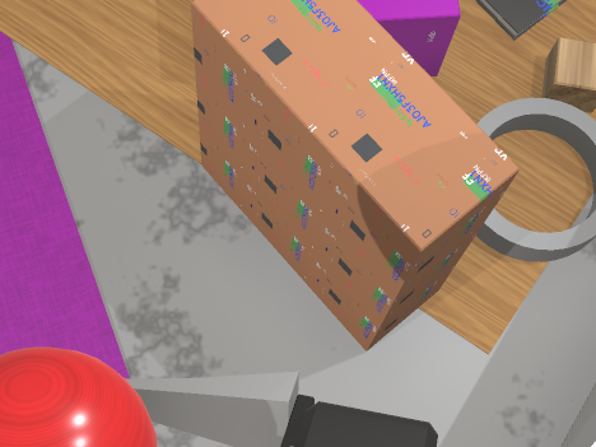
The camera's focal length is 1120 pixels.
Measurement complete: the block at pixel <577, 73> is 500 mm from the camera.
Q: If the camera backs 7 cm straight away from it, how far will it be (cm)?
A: 57 cm
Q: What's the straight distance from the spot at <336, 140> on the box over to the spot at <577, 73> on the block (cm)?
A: 18.9 cm
